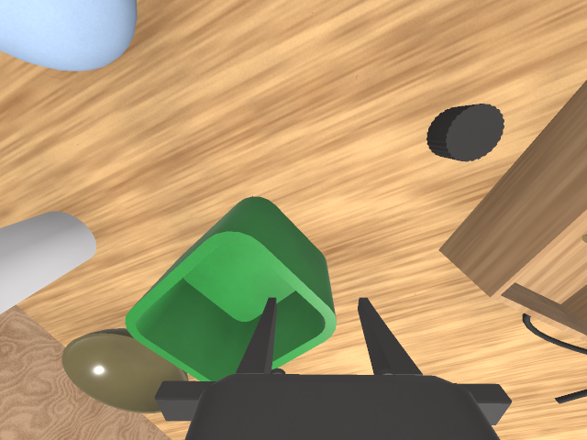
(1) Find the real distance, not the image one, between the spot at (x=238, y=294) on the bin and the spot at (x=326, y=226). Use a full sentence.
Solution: In the real scene, the spot at (x=238, y=294) on the bin and the spot at (x=326, y=226) are separated by 91mm, point to point.
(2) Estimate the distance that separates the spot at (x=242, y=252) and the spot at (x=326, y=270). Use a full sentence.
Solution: The Euclidean distance from the spot at (x=242, y=252) to the spot at (x=326, y=270) measures 62mm.
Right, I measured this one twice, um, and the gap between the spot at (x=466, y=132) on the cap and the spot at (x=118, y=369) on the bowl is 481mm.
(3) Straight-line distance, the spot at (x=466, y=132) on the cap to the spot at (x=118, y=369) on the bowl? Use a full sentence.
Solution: The segment joining the spot at (x=466, y=132) on the cap and the spot at (x=118, y=369) on the bowl has a length of 481mm.
